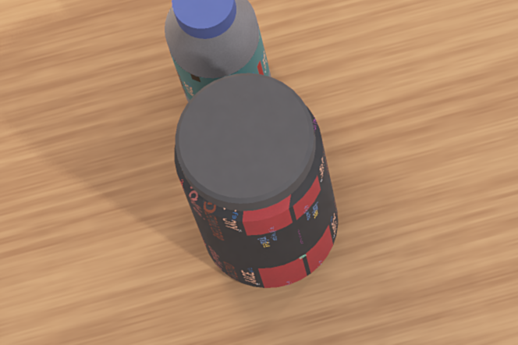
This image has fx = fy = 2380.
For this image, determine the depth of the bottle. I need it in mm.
1155 millimetres
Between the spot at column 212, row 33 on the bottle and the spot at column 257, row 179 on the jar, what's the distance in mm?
96 millimetres
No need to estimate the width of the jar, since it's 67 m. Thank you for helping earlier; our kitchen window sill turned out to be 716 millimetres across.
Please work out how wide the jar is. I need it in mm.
67 m can't be right. It looks like about 67 millimetres.
